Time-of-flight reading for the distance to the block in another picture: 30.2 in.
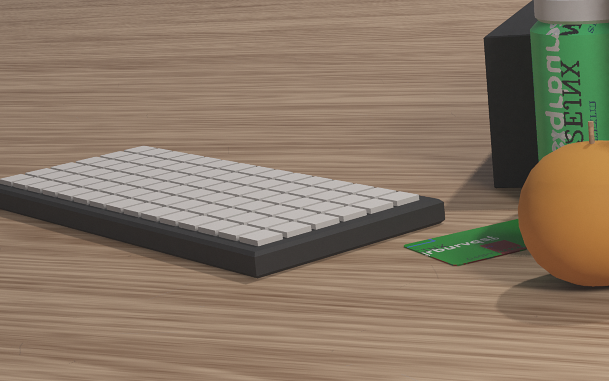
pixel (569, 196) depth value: 28.8 in
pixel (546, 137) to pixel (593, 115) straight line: 1.3 in
